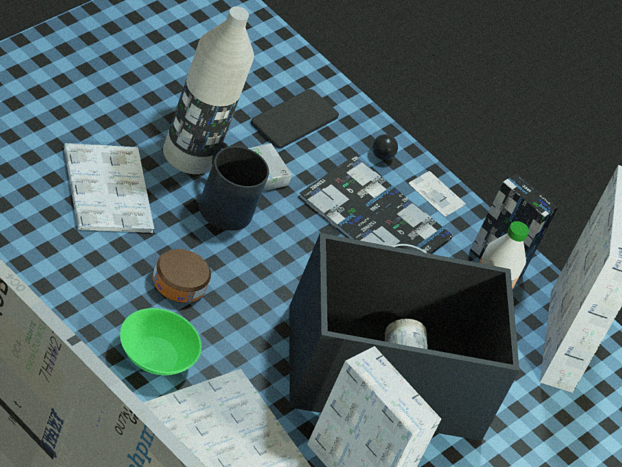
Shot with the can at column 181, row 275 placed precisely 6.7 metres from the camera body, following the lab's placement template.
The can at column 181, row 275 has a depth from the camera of 6.7 metres.
